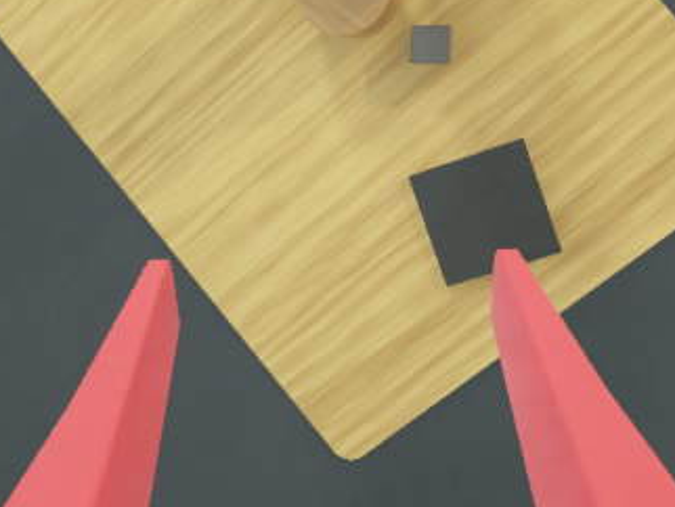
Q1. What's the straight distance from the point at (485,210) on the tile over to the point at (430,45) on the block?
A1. 8.7 cm

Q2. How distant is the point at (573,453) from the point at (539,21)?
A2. 35.3 cm

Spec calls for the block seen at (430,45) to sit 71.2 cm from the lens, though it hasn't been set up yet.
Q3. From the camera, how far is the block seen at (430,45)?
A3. 42.3 cm

